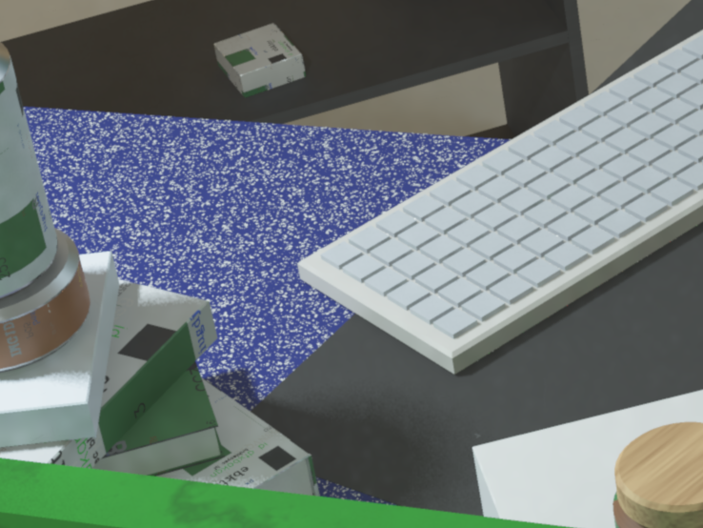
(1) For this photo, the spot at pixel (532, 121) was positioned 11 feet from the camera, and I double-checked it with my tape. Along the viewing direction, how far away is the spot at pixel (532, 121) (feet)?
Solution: 11
